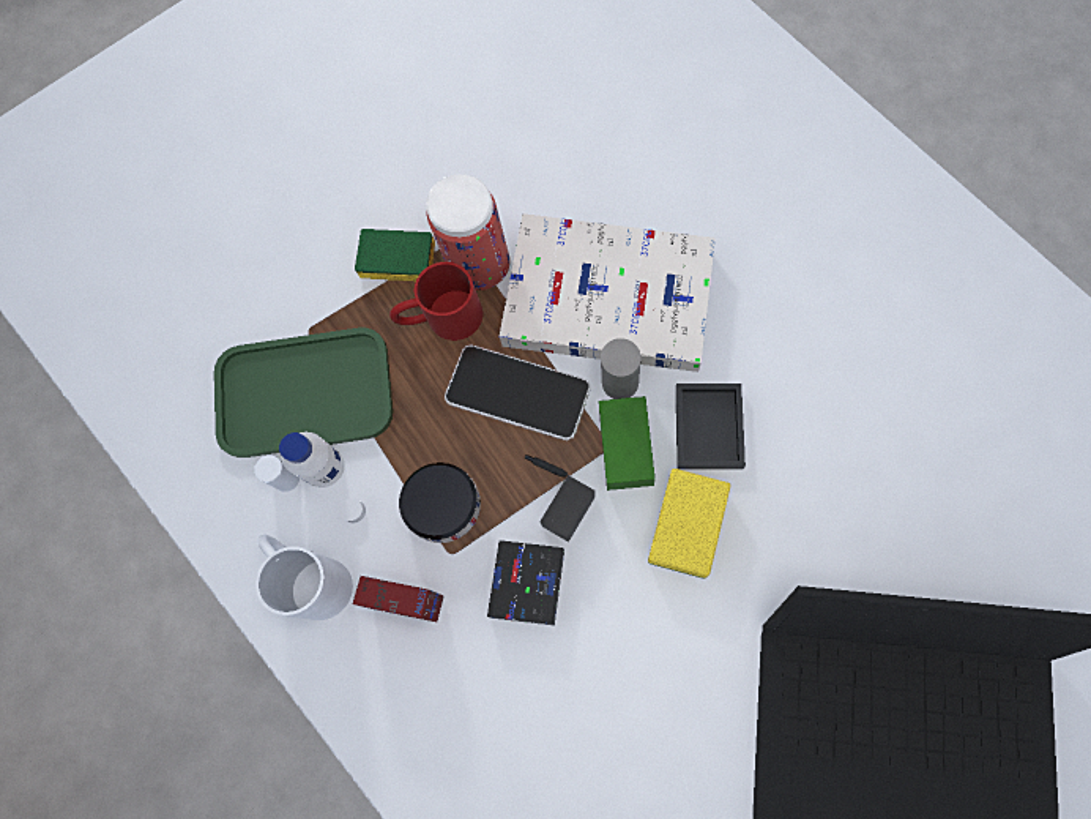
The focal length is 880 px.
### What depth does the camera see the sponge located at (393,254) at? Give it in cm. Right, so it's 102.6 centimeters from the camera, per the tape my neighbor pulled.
102.6 centimeters.

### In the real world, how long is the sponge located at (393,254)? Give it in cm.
8.9 centimeters.

